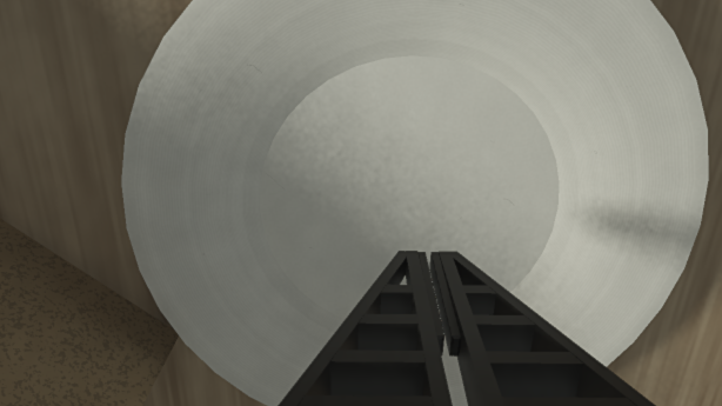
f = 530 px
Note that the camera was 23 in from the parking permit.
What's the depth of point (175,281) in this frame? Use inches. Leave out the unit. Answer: 5.7
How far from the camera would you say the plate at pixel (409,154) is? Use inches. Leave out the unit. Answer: 5.5
